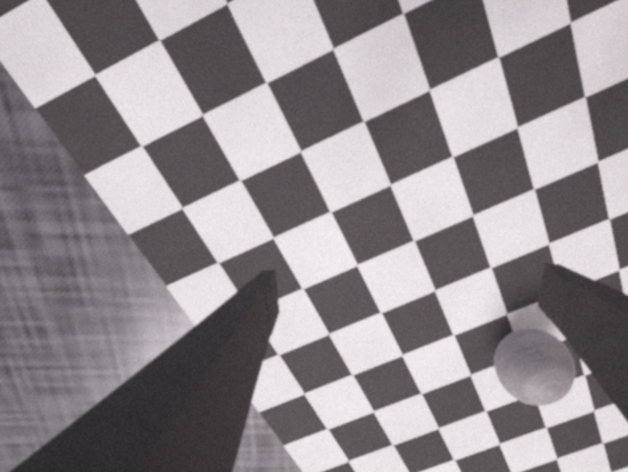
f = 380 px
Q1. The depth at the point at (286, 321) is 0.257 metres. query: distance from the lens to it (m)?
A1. 0.257 metres

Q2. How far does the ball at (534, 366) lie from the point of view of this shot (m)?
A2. 0.21 metres

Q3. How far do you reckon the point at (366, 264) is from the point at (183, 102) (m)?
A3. 0.139 metres

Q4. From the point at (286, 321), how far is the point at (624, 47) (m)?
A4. 0.253 metres

